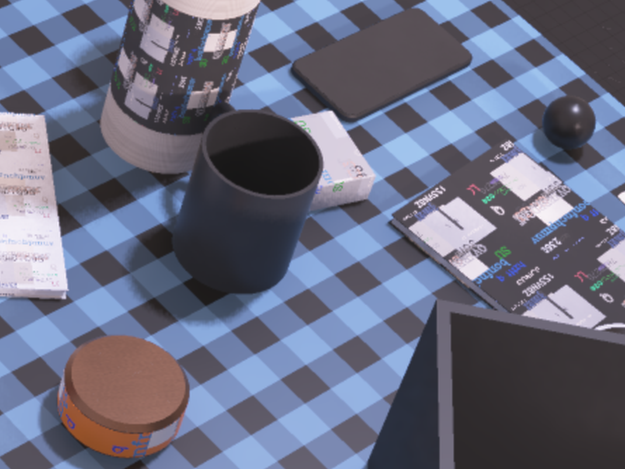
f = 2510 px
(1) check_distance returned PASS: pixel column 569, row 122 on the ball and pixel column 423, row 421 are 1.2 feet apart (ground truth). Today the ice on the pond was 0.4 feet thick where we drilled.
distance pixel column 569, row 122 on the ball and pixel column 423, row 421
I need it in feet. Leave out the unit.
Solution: 1.2
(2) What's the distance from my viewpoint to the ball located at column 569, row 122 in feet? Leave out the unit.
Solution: 5.1
